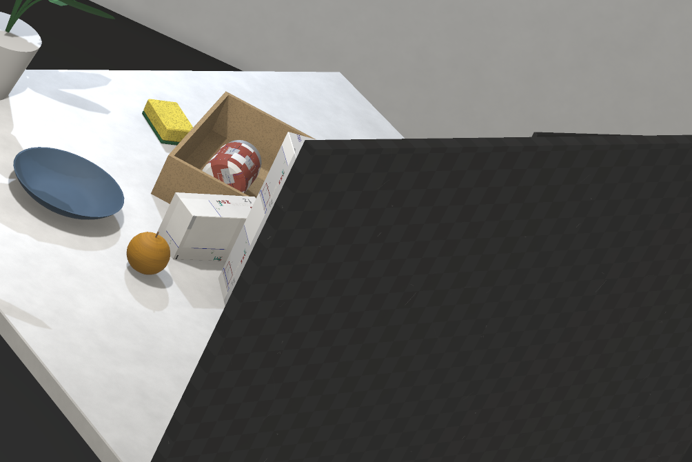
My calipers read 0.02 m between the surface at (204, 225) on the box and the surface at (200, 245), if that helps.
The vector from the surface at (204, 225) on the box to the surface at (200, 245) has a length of 0.02 m.
